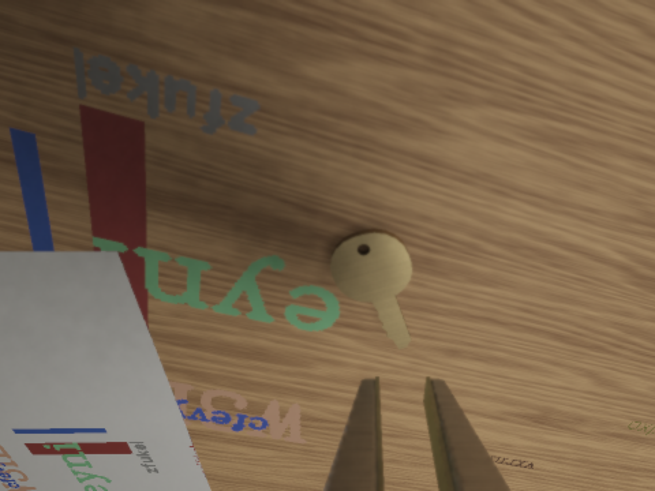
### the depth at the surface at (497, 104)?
The depth is 0.085 meters.

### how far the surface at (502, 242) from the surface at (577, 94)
Around 0.044 meters.

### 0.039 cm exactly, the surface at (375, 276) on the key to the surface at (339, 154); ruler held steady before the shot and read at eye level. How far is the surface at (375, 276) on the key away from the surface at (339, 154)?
It looks closer to 0.039 meters, so I'd double-check that 0.039 cm.

